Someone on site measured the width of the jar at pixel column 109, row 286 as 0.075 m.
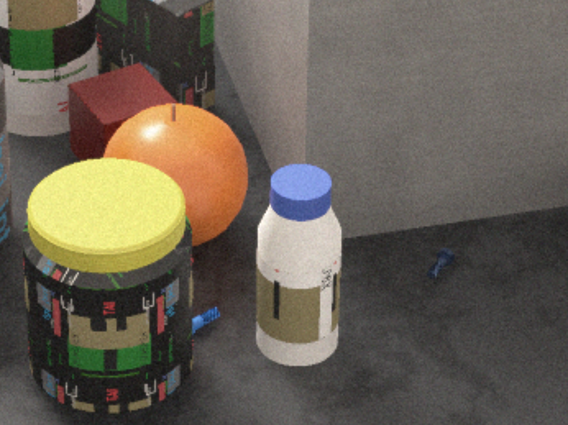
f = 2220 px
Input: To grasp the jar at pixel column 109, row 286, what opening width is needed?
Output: 0.075 m.
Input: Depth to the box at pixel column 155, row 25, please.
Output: 1.208 m.
